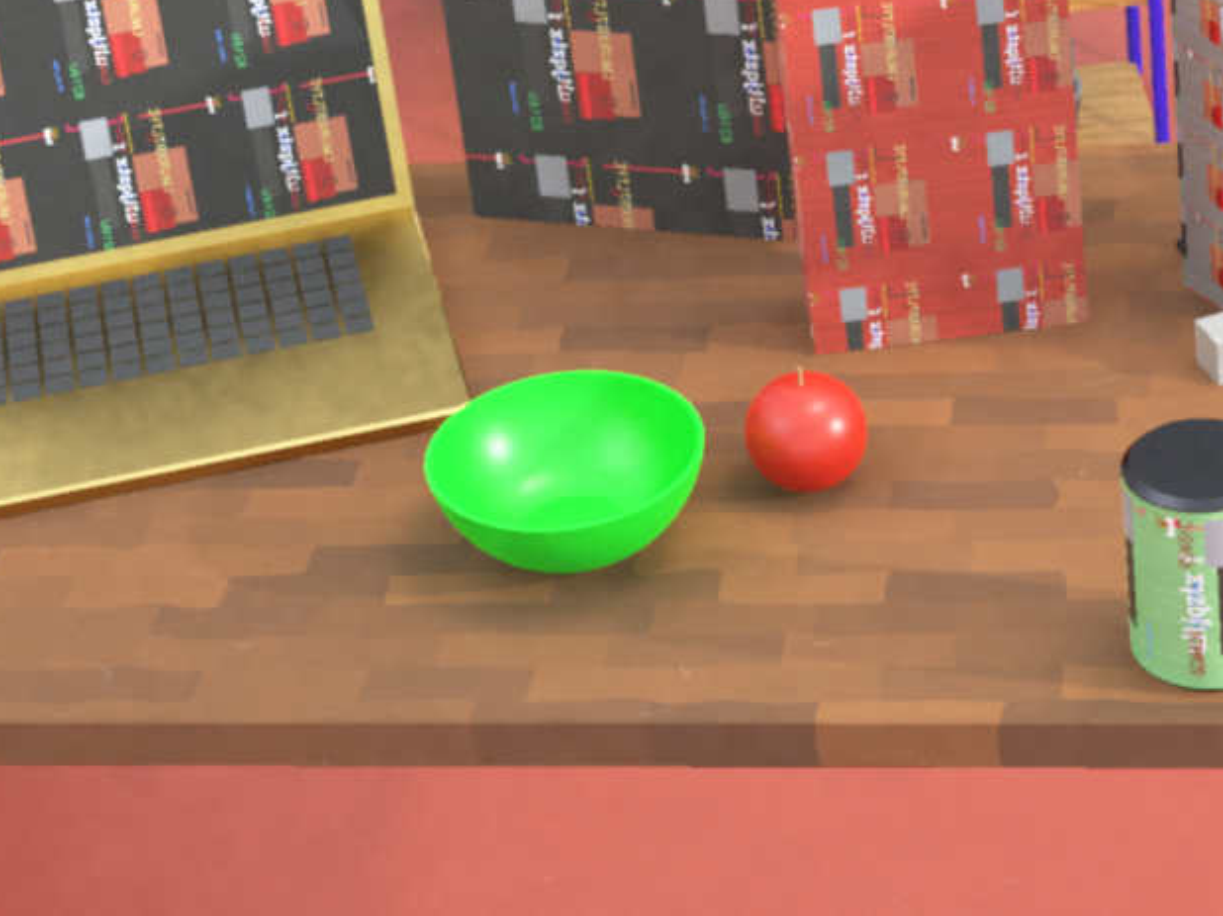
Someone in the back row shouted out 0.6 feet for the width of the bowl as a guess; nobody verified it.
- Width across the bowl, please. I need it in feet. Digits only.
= 0.5
